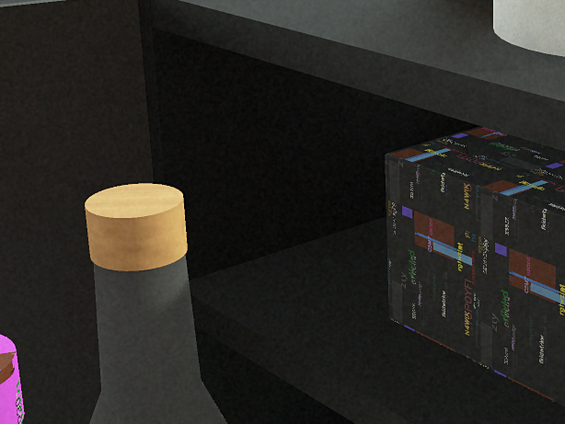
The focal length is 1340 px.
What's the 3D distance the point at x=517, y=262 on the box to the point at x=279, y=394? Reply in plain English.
Around 233 mm.
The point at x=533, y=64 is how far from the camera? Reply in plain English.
Estimated at 472 mm.
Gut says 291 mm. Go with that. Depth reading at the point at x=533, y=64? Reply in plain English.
It's roughly 472 mm from the lens.
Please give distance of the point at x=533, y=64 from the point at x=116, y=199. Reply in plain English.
Estimated: 159 mm.
